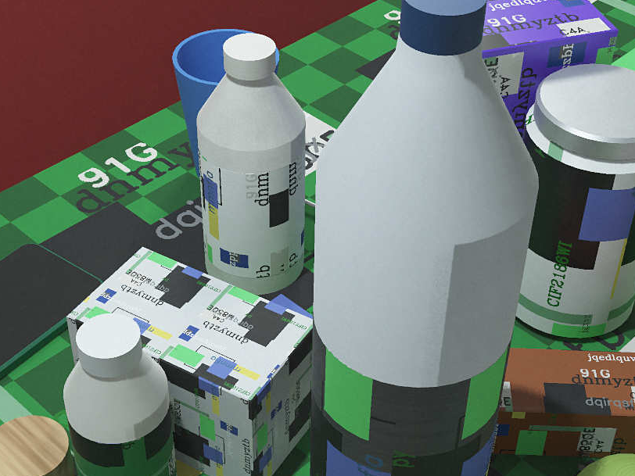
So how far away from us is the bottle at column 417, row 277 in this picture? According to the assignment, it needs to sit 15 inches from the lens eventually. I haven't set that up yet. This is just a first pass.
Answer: Approximately 17.2 inches
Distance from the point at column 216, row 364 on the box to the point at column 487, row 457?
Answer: Approximately 5.7 inches
